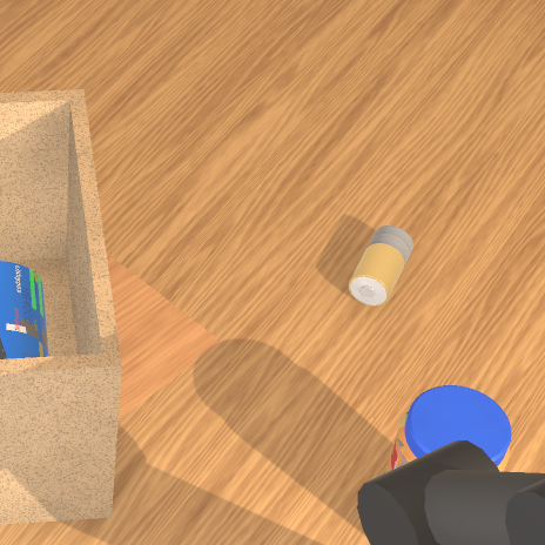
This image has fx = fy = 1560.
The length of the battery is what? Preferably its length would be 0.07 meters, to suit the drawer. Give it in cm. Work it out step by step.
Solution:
Depth ≈ 123.4 cm
Edge pixels: (363, 302), (399, 228)
Apparent size = √((399 - 363)² + (302 - 228)²) = 82 px
Physical size = depth × apparent size / focal length = 123.4 × 82 / 1560 = 6.5 cm
